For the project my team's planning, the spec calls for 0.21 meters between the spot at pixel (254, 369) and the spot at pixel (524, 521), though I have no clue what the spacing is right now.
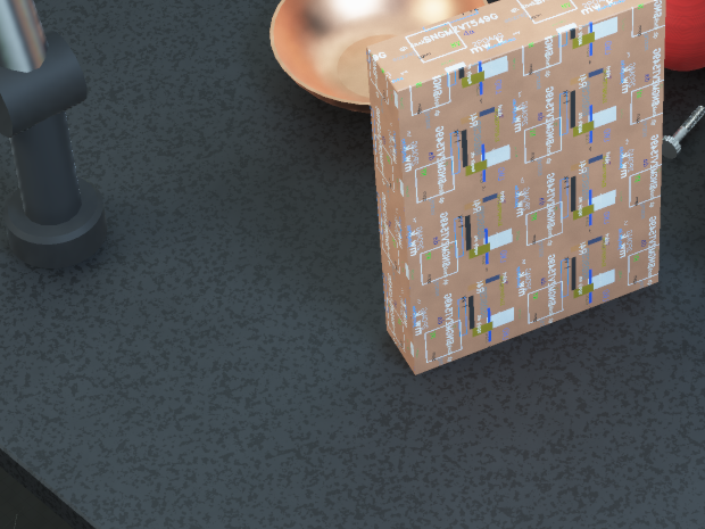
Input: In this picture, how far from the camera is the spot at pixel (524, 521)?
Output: 2.05 meters or so.
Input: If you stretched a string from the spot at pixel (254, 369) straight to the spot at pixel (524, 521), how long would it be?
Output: Around 0.25 meters.
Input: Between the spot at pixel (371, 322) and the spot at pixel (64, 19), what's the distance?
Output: 0.44 meters
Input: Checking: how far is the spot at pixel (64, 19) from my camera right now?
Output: The camera is 2.44 meters from the spot at pixel (64, 19).
